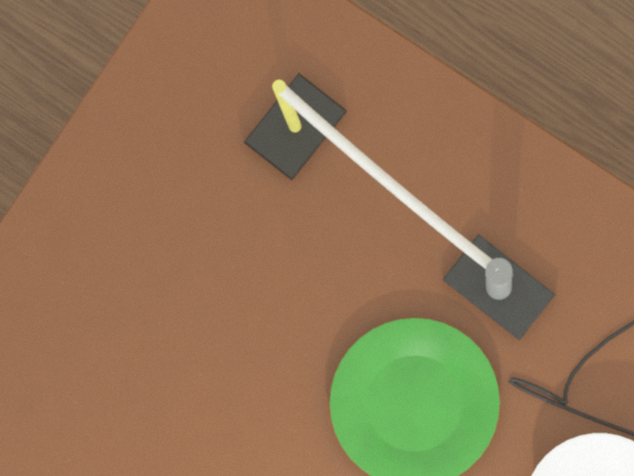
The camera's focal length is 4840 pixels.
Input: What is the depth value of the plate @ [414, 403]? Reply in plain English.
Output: Looks like 5.32 m.
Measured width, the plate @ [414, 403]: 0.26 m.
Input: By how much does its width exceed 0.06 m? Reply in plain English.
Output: Going by the figure you gave, it's 0.2 m.
